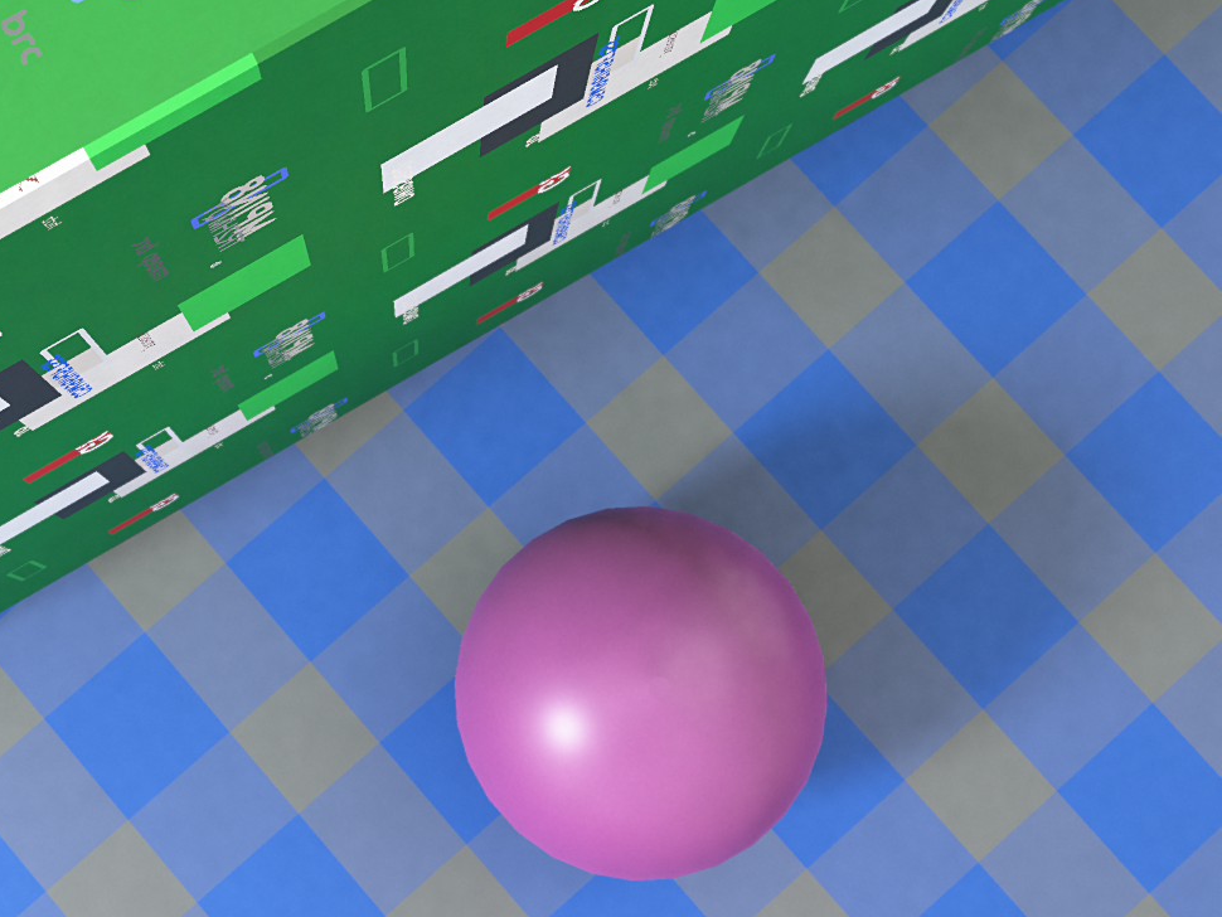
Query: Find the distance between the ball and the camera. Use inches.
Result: Around 11.3 inches
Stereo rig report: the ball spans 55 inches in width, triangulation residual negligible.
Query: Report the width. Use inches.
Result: Roughly 2.1 inches. The 55 inches figure must have the wrong number or unit.
